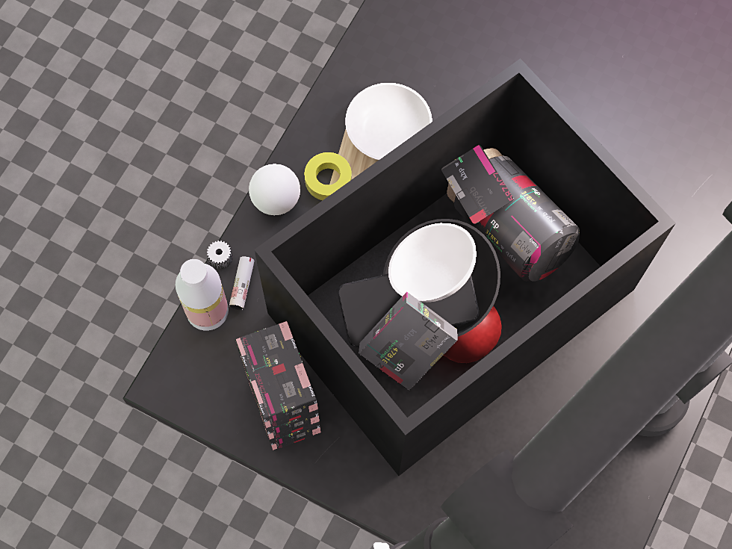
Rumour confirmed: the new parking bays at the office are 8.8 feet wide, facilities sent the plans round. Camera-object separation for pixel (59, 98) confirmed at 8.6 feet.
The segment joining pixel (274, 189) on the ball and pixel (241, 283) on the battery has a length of 0.4 feet.
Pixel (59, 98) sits 8.6 feet from the camera.
